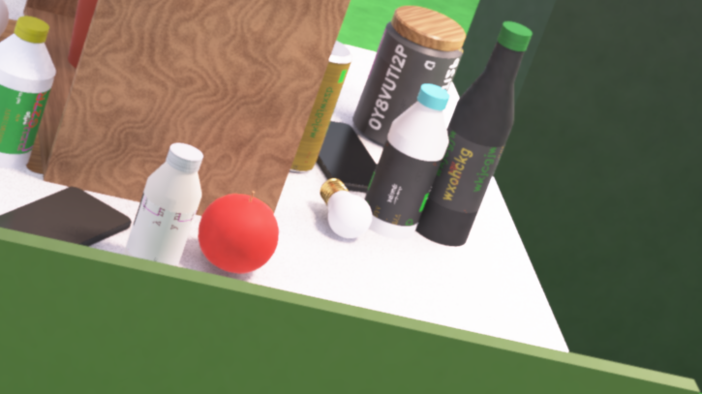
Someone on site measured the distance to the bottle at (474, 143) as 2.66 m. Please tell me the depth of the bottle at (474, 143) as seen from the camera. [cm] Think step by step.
Distance from the camera = 266.0 cm, as given
There's nothing to calculate: the depth is 266.0 cm.
